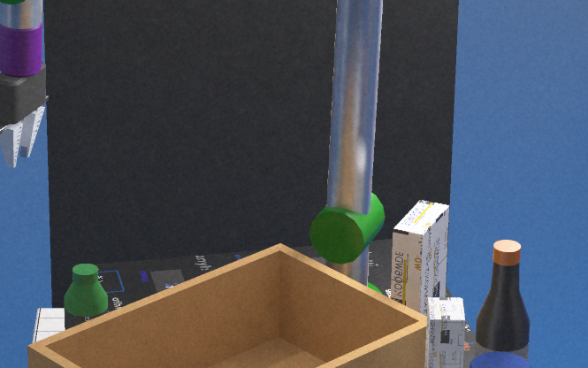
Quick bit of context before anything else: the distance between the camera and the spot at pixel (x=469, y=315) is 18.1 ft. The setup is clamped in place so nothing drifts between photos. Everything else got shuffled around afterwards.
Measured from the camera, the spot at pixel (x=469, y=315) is 18.1 ft away.
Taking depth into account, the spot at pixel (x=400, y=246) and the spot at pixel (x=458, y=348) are 1 ft apart.
